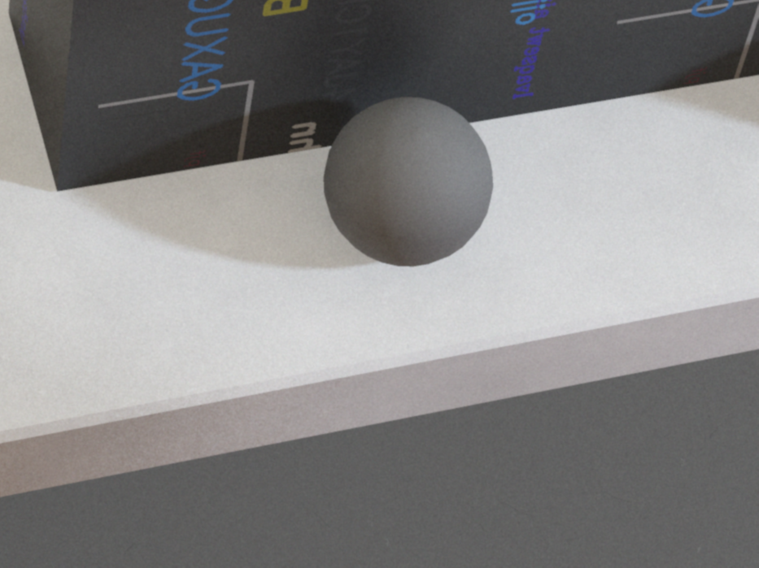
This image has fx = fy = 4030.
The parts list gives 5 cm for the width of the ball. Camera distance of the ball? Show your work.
Actual size: about 5.0 cm, as given
Opposite edges: (348, 241), (468, 122)
Size in pixels = sqrt((468 - 348)^2 + (241 - 122)^2) = 169 px
Depth = focal length * actual size / size in pixels = 4030 * 5.0 / 169 = 119.2 cm
